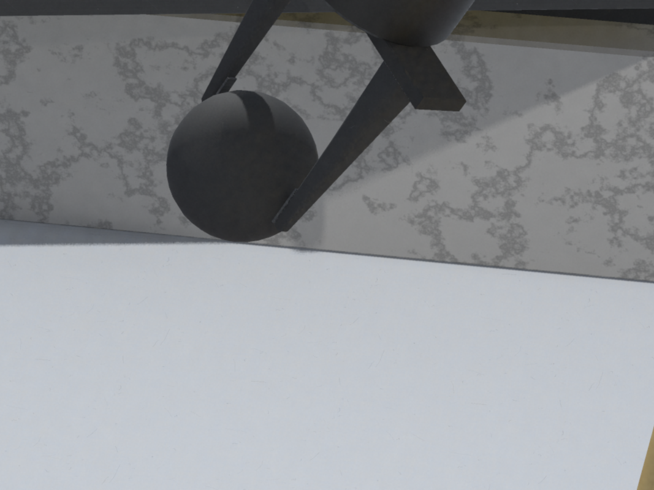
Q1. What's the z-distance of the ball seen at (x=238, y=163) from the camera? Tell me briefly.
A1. Roughly 1.2 m.

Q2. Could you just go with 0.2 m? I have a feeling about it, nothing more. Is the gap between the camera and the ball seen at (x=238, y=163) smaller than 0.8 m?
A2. no

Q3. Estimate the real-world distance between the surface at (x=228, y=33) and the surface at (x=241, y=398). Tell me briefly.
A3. About 0.3 m apart.

